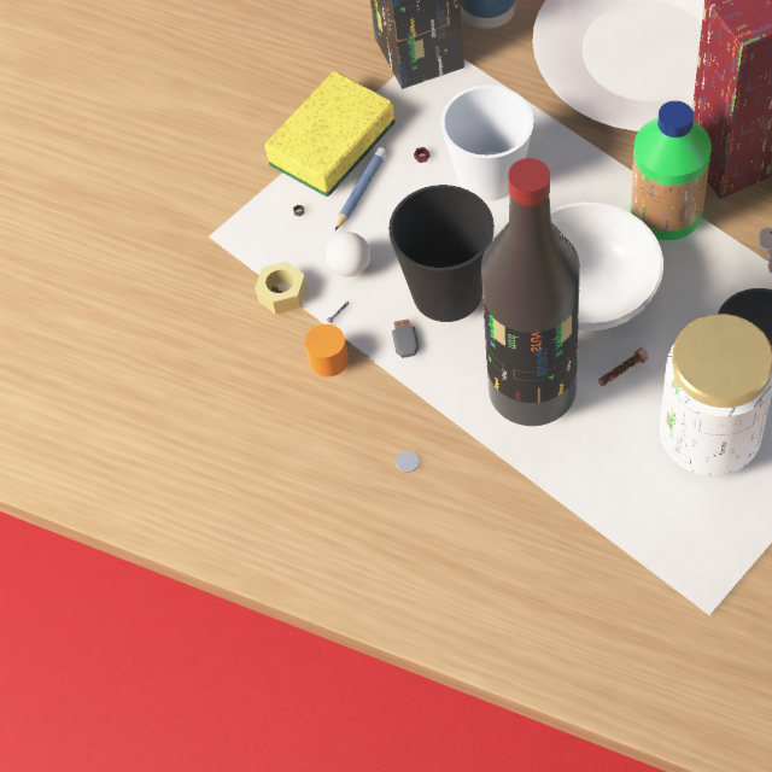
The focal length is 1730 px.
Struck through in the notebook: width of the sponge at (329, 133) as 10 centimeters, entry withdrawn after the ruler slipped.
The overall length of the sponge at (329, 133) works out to 11 centimeters.
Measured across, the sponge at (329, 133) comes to 8 centimeters.
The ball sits 151 centimeters from the camera.
